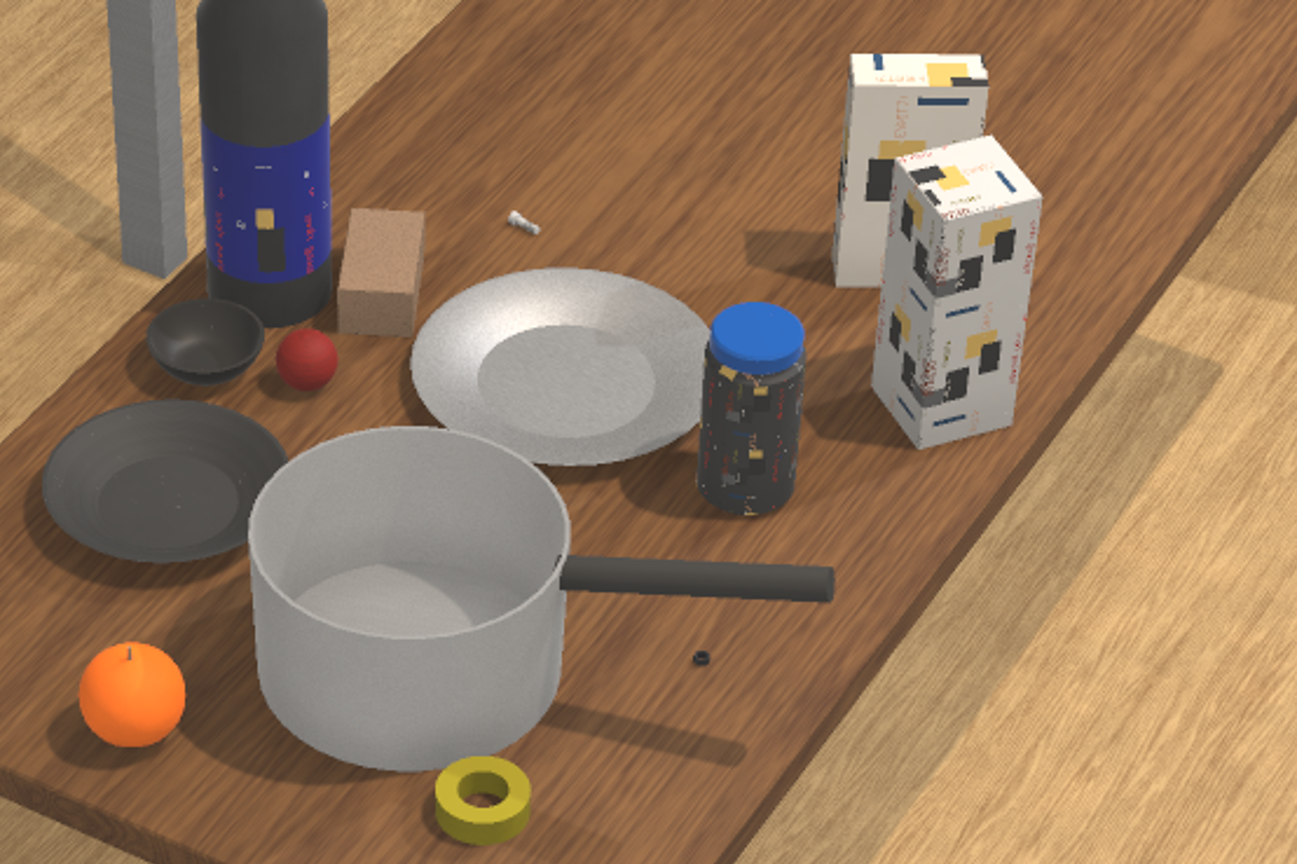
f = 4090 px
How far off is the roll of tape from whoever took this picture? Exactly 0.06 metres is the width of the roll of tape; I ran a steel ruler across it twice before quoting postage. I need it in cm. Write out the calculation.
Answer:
Real size = 6.0 cm (from the question)
Edges: (436, 800), (530, 800)
Size in pixels = 530 − 436 = 94 px
Depth = focal length × real size / size in pixels = 4090 × 6.0 / 94 = 261.1 cm
